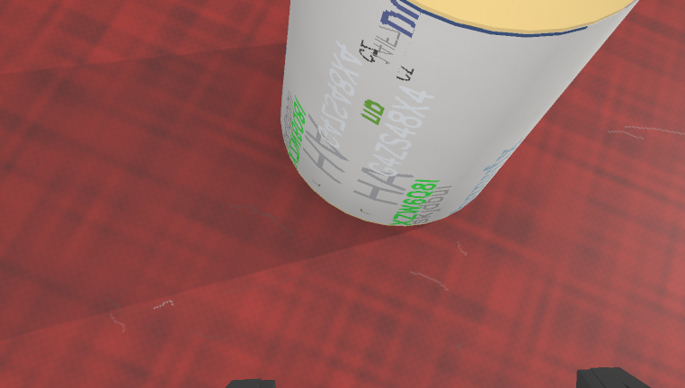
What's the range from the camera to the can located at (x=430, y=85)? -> Roughly 137 millimeters.
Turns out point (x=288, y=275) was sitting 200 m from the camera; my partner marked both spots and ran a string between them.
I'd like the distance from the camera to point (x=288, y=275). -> It looks closer to 205 millimeters, so I'd double-check that 200 m.
